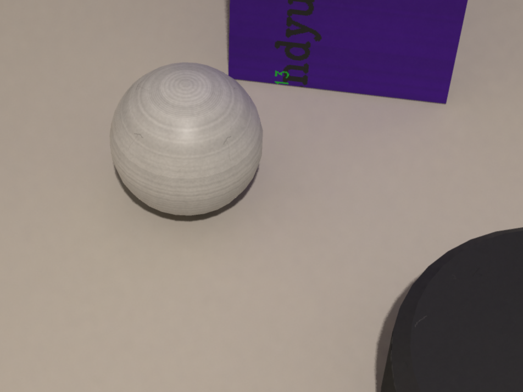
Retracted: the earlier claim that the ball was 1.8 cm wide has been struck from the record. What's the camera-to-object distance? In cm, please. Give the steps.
Actual size ≈ 4.2 cm
Edges: (132, 192), (240, 85)
Size in pixels = sqrt((240 - 132)^2 + (192 - 85)^2) = 152 px
Focal length ≈ 1240 px
Depth = focal length * actual size / size in pixels = 1240 * 4.2 / 152 = 34.3 cm
